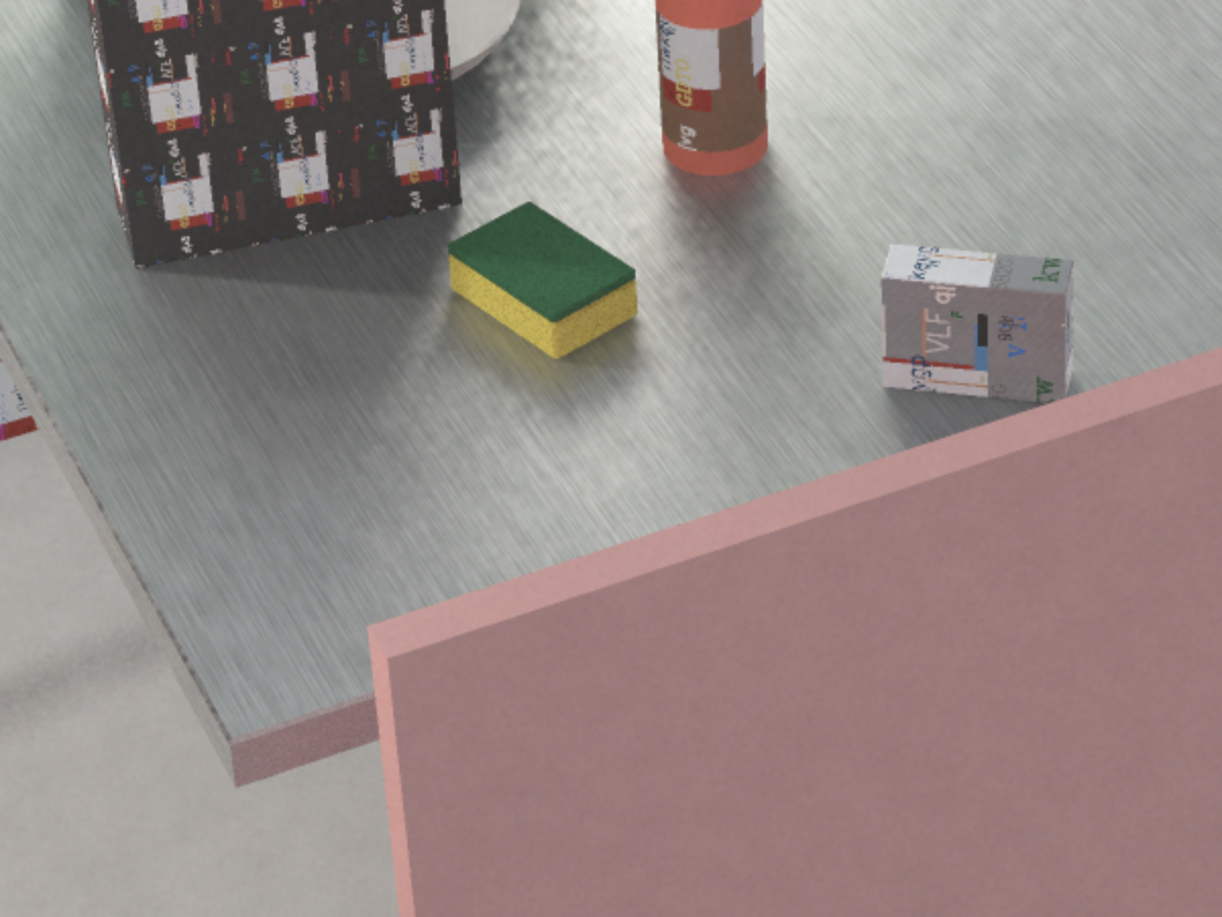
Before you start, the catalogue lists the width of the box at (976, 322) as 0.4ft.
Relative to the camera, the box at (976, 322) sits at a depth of 9ft.
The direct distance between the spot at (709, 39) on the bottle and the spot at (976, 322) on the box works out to 1ft.
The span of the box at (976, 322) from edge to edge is 0.4ft.
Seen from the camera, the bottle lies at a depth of 9.6ft.
